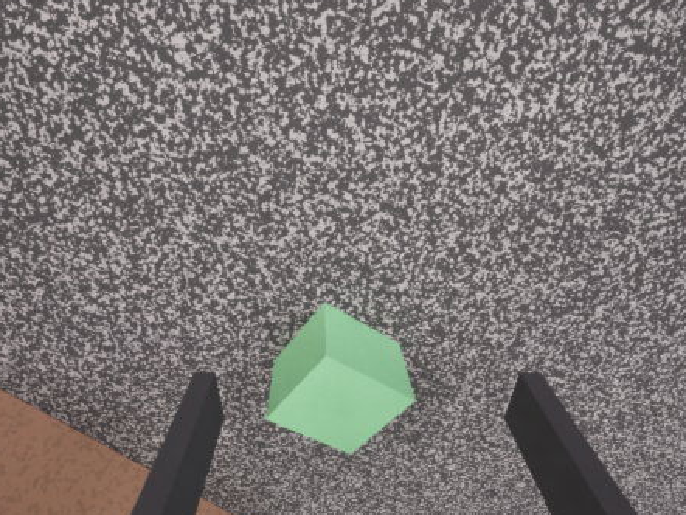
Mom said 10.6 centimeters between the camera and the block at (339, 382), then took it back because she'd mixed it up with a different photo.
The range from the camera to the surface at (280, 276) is 9.8 centimeters.
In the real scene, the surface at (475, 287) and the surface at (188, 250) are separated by 8.2 centimeters, point to point.
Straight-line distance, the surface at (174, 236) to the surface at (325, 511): 14.5 centimeters.
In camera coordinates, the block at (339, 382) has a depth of 9 centimeters.
